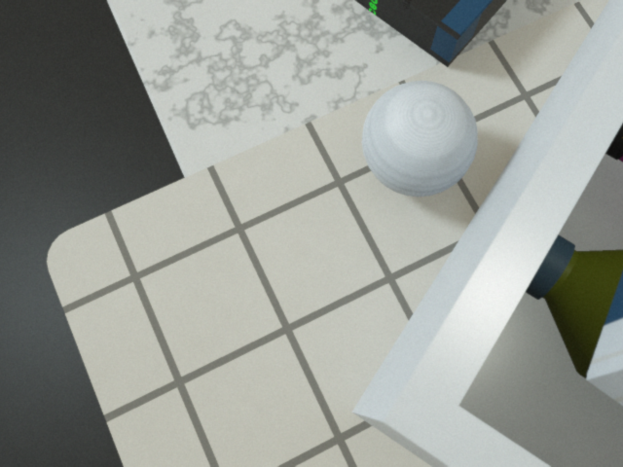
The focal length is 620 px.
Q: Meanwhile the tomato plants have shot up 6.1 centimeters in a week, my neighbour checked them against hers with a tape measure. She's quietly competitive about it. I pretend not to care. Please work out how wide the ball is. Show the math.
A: Distance from the camera ≈ 29.1 cm
Edge pixels: (362, 138), (477, 138)
Size in the image = 477 − 362 = 115 px
Real size = distance from the camera × size in the image / focal length = 29.1 × 115 / 620 = 5.4 cm
